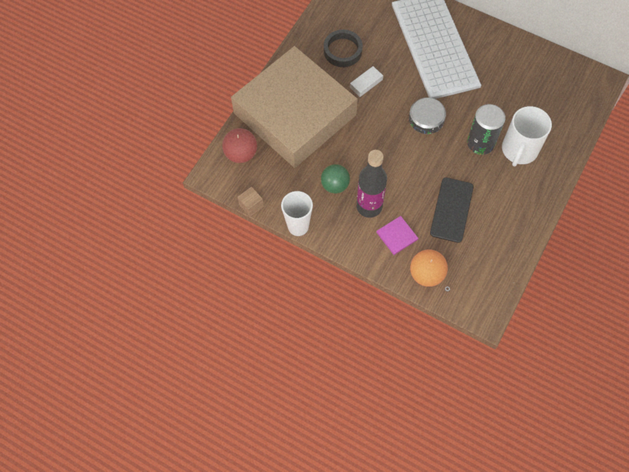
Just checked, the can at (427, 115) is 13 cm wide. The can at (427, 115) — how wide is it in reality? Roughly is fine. 13 cm
